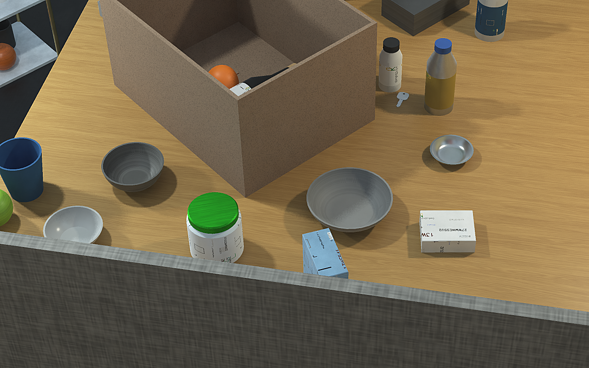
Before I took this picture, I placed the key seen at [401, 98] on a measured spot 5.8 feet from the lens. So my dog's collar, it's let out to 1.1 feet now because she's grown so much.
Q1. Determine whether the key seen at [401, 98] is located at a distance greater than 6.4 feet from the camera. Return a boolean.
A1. False

